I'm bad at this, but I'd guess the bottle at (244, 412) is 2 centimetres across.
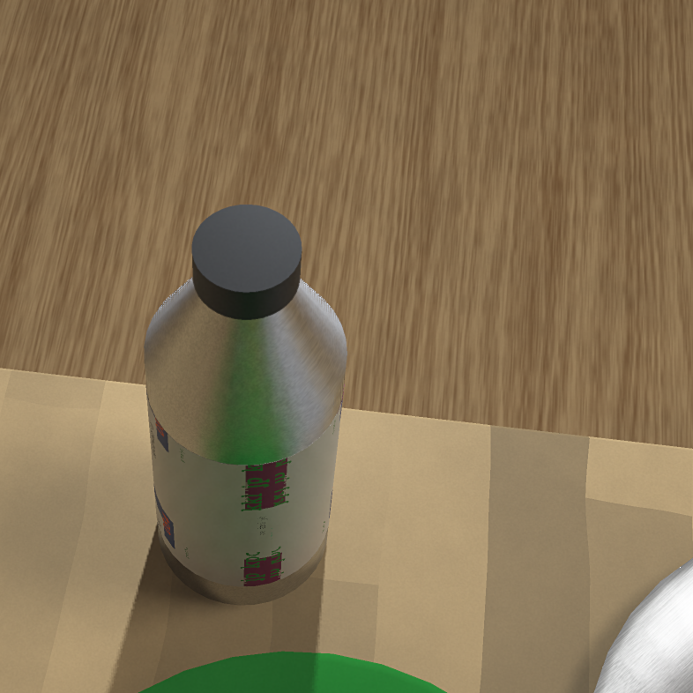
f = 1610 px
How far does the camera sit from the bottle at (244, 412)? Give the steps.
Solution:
Physical size ≈ 5.8 cm
Edges: (147, 404), (341, 404)
Size in pixels = 341 - 147 = 194 px
Depth = focal length * physical size / size in pixels = 1610 * 5.8 / 194 = 48.1 cm
